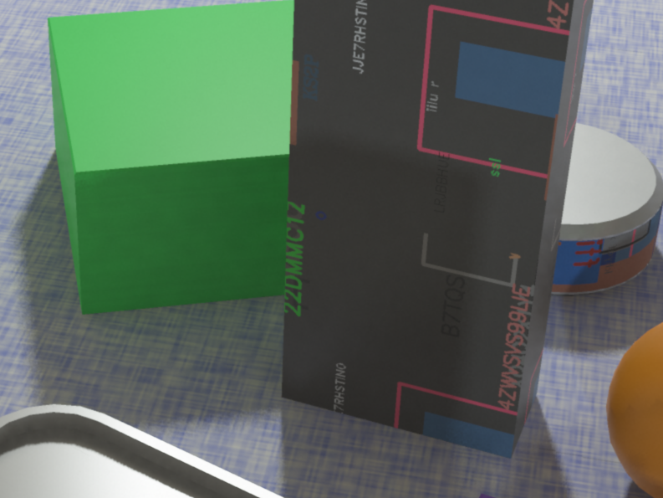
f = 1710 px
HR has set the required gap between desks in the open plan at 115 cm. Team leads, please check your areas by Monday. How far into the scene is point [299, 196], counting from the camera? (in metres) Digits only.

0.576

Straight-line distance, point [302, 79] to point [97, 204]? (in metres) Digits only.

0.122

